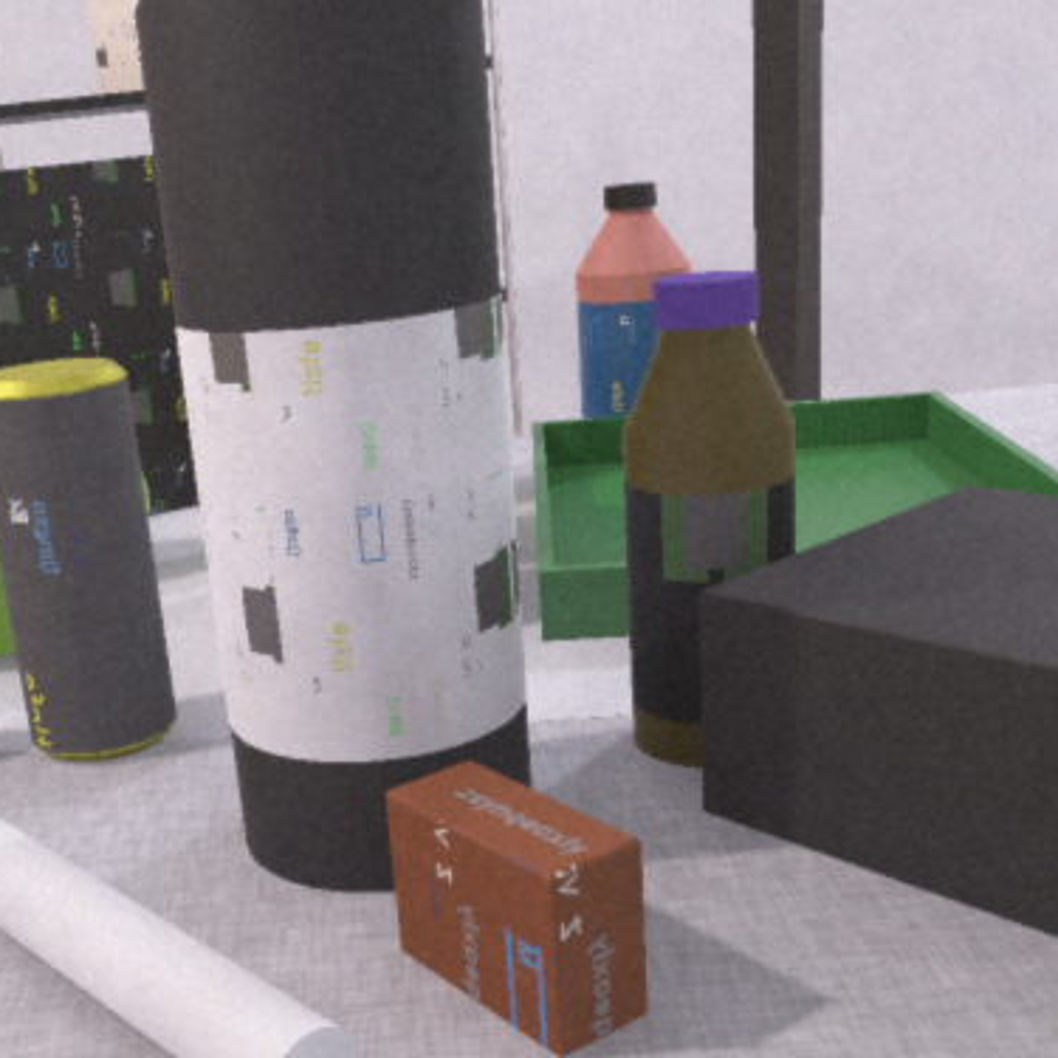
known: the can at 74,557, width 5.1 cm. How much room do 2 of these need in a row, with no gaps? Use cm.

Going by the figure you gave, it's 10.2 centimetres.

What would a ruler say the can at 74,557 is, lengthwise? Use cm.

13.7 centimetres end to end.

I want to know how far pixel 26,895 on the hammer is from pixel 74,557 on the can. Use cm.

Straight line: 14.4 centimetres.

